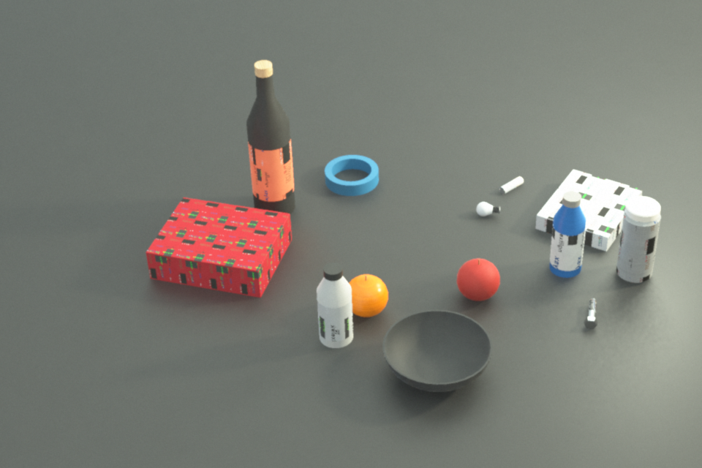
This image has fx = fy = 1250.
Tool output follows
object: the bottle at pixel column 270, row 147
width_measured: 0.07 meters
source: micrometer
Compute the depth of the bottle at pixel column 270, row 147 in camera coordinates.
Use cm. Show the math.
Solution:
True size = 7.0 cm, as given
Opposite edges: (248, 138), (289, 135)
Size in pixels = √((289 − 248)² + (138 − 135)²) = 41 px
Distance from the camera = focal length × true size ÷ size in pixels = 1250 × 7.0 ÷ 41 = 213.4 cm
